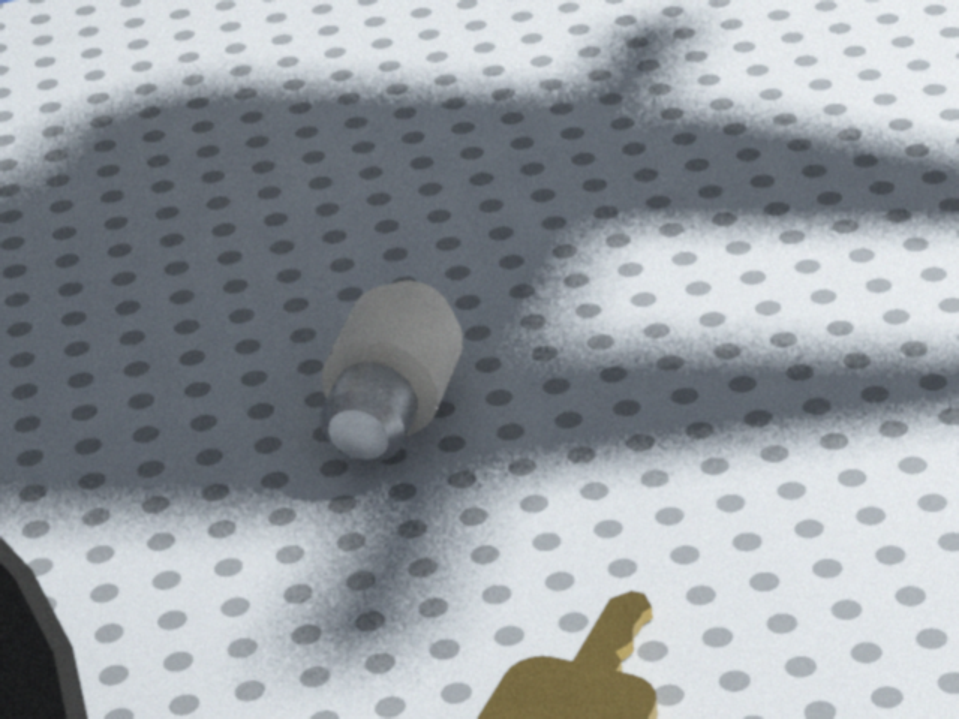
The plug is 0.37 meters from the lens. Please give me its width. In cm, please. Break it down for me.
Depth ≈ 37.0 cm (from the question)
Opposite edges: (334, 344), (441, 397)
Size in pixels = √((441 − 334)² + (397 − 344)²) = 119 px
Focal length ≈ 2710 px
Physical size = depth × size in pixels ÷ focal length = 37.0 × 119 ÷ 2710 = 1.6 cm
